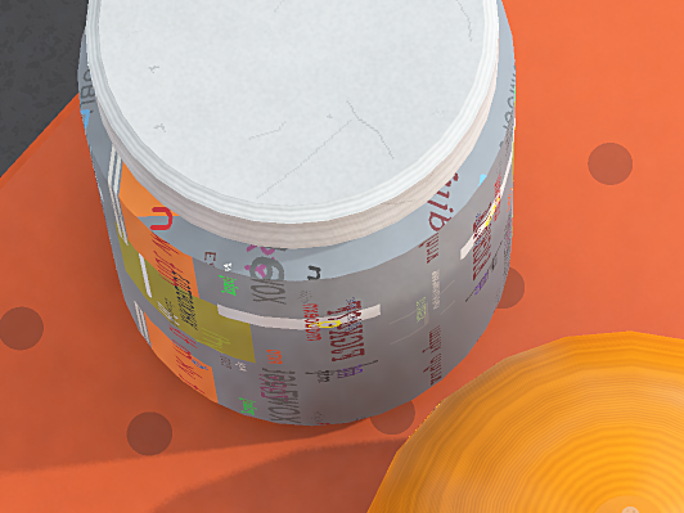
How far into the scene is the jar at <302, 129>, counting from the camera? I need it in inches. Close to 26.3 inches.
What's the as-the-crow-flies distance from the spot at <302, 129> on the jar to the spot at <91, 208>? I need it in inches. Close to 4.3 inches.
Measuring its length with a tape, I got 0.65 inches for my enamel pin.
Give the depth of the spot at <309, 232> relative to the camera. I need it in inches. The camera is 26.3 inches from the spot at <309, 232>.
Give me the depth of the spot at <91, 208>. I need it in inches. Its depth is about 30.3 inches.
